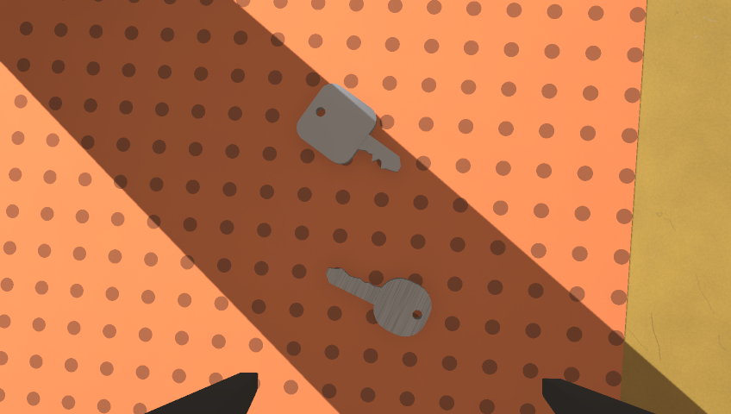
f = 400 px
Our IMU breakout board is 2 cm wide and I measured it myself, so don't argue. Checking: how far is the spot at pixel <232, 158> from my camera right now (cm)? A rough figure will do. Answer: 17 cm
